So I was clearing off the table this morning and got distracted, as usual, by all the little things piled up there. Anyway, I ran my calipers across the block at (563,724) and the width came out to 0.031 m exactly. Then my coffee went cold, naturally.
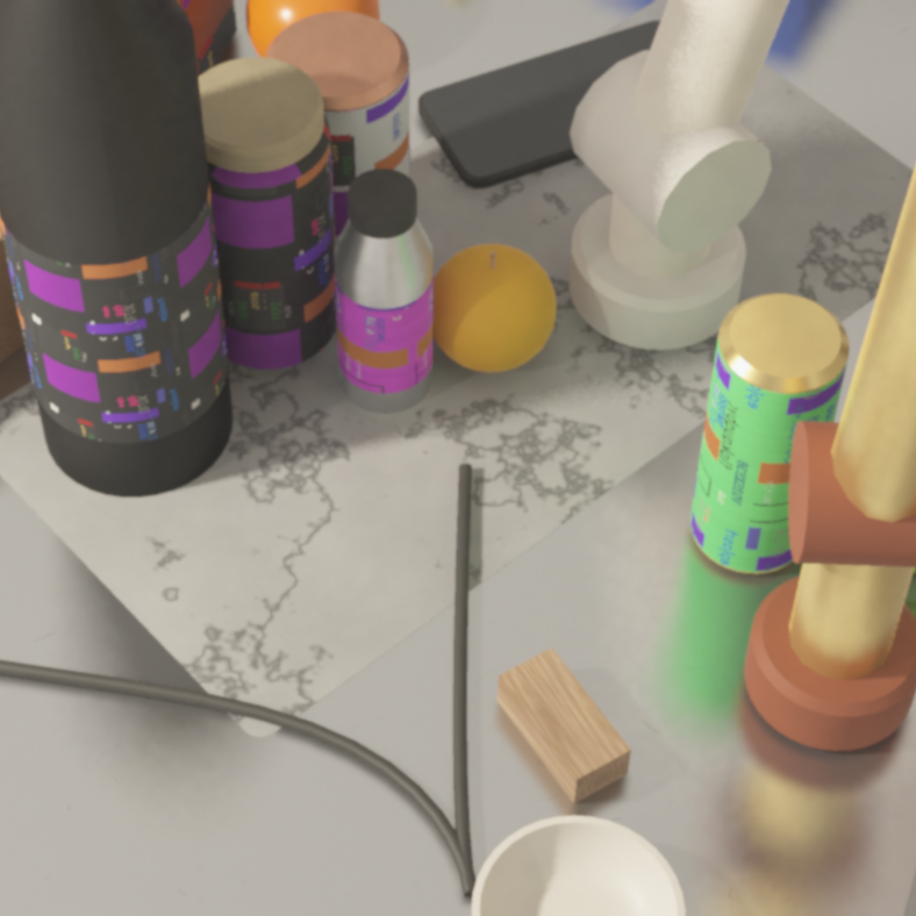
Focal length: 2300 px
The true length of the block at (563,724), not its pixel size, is 0.062 m.
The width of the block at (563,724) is 0.031 m.
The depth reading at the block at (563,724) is 0.941 m.
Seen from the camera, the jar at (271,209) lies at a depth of 0.992 m.
